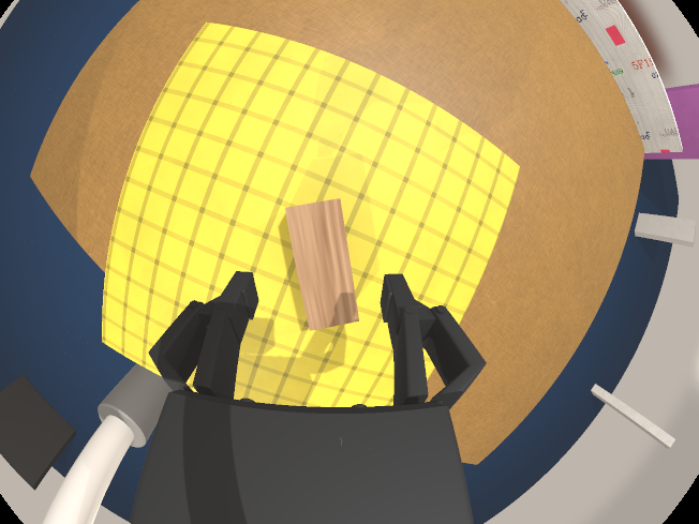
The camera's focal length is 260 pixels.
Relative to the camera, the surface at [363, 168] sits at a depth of 22.6 cm.
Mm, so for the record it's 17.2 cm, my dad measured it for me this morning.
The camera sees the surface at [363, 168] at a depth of 17.2 cm.
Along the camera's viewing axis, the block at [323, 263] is 15.1 cm out.
